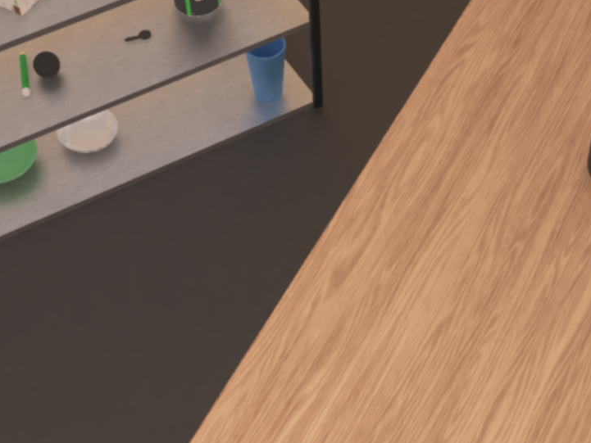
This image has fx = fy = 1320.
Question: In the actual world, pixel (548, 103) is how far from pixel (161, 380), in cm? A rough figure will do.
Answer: 91 cm

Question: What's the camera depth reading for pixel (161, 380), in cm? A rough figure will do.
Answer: 189 cm

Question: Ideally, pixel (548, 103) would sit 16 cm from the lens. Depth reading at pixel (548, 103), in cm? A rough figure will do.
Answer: 115 cm

